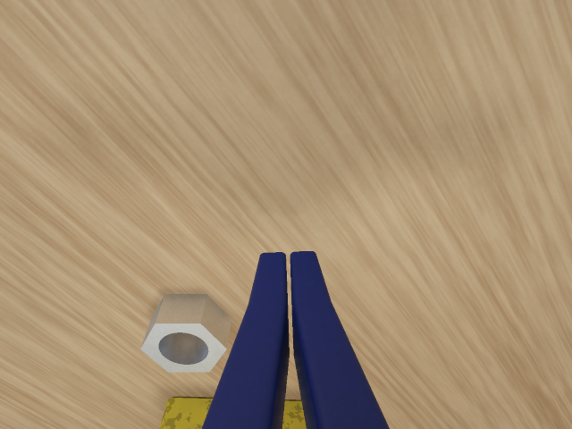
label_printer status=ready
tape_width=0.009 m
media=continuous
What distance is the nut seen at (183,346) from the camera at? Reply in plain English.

Depth: 0.162 m.

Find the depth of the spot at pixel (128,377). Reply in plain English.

I'd say 0.184 m.

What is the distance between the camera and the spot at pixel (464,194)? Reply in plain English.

About 0.13 m from the camera.

